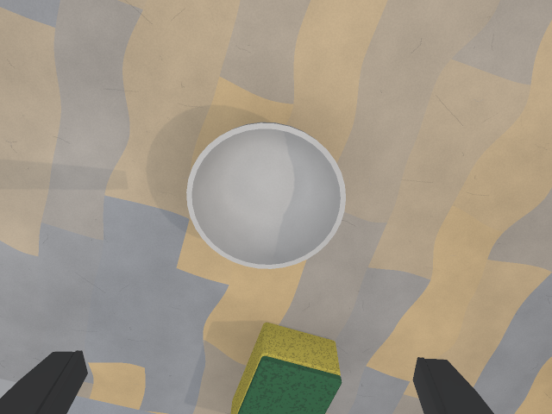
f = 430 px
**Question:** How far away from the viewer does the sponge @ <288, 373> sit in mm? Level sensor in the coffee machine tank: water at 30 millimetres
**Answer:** 283 millimetres

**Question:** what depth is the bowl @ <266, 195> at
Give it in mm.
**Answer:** 268 millimetres

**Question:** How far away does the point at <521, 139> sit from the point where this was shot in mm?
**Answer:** 255 millimetres

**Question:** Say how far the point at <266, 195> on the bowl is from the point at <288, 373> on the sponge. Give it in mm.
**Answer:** 119 millimetres

